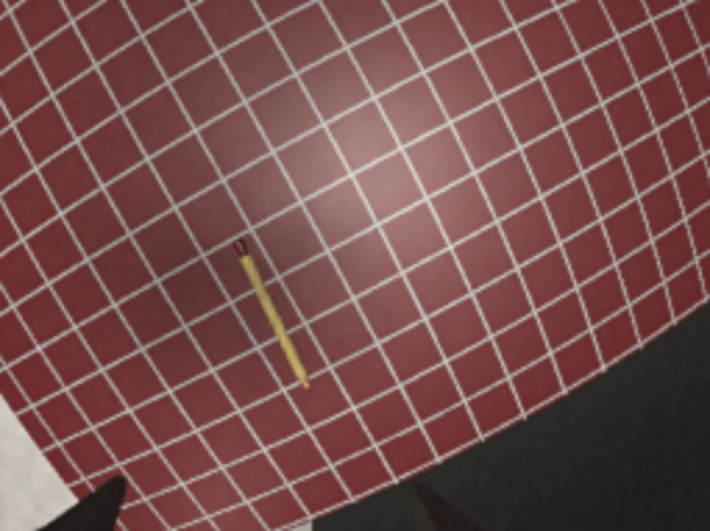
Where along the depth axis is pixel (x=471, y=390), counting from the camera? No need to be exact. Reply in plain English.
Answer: Roughly 39 centimetres from the viewpoint.
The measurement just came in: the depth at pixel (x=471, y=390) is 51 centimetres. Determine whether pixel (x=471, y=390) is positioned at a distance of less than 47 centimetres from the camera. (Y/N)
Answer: N
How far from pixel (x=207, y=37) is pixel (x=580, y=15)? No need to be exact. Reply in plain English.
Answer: It comes to 33 centimetres.
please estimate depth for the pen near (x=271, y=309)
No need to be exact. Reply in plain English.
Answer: Depth: 46 centimetres.
